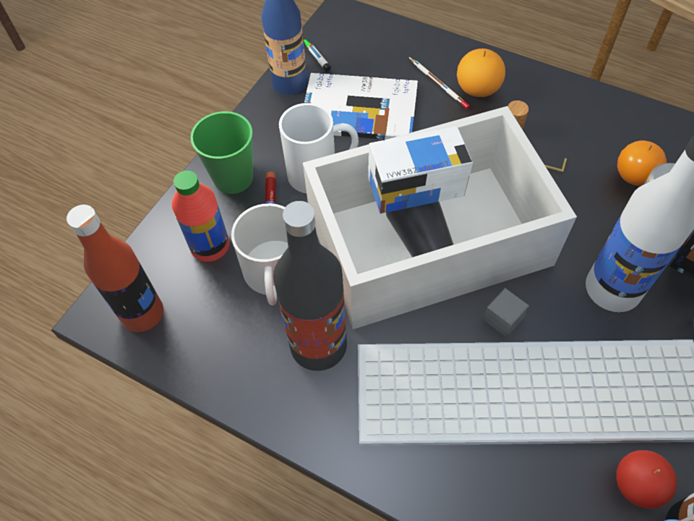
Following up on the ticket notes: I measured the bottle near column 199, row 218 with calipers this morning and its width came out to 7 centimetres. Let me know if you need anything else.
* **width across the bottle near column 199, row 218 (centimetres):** 7
